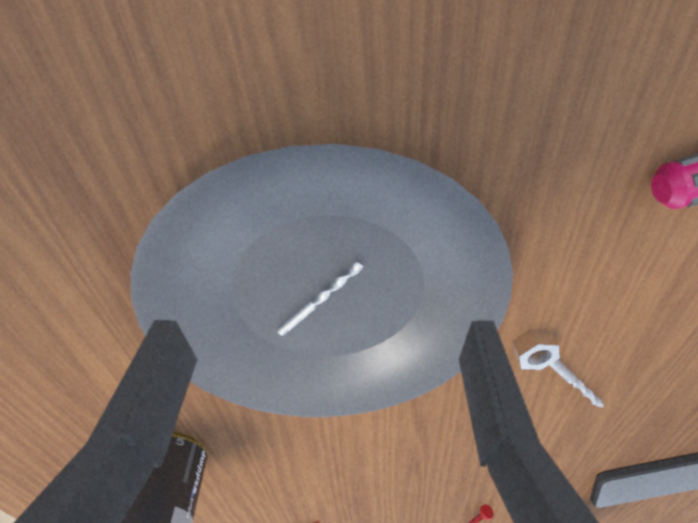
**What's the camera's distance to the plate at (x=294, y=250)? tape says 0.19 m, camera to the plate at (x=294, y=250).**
0.19 m

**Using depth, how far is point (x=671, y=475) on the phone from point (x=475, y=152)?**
0.46 m

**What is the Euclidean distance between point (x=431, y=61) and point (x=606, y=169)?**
0.1 m

